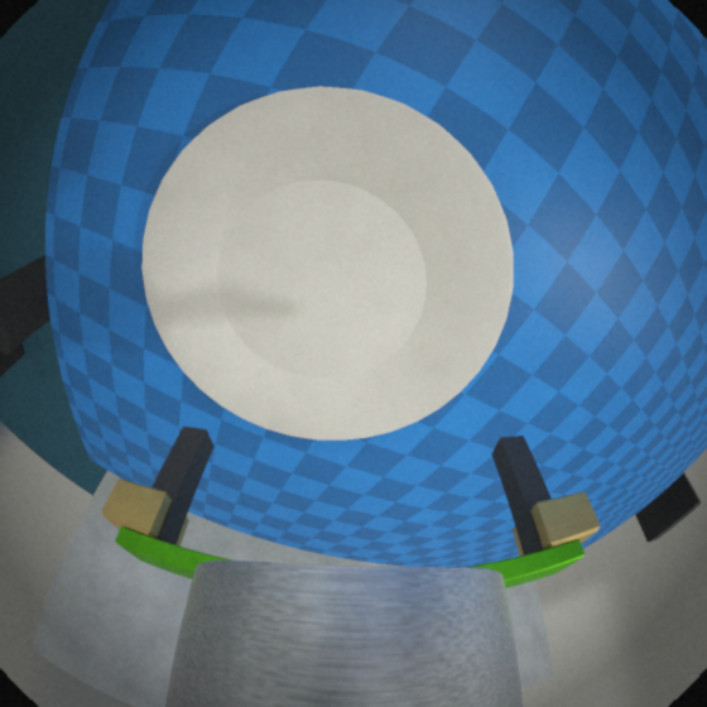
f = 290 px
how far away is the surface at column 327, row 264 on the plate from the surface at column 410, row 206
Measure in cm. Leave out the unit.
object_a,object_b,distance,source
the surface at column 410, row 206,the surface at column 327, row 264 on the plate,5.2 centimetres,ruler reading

5.2

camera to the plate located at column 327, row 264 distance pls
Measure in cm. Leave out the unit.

14.8

